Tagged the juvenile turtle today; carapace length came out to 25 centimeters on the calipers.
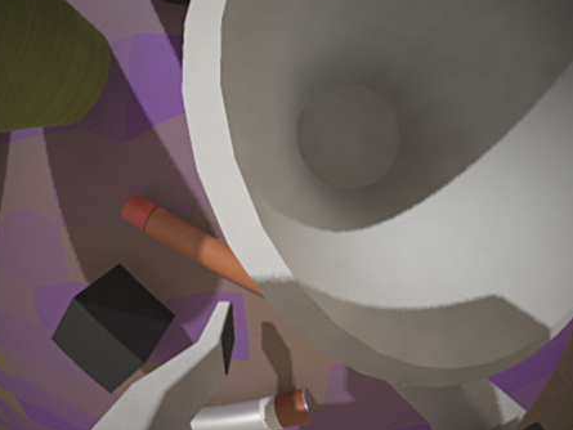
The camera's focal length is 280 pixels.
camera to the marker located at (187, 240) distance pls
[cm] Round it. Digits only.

11

